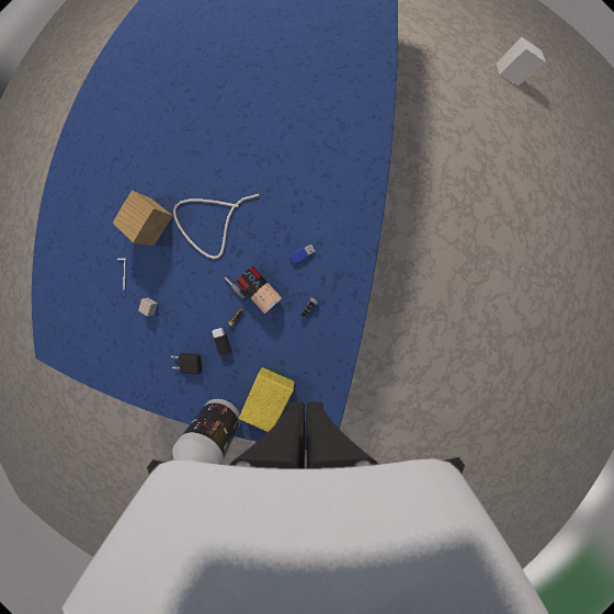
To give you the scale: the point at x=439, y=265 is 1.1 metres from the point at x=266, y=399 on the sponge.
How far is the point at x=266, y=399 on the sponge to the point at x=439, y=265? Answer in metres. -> 1.1 m
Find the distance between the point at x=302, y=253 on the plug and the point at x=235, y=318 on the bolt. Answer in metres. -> 0.137 m
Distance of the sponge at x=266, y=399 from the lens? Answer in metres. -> 0.366 m
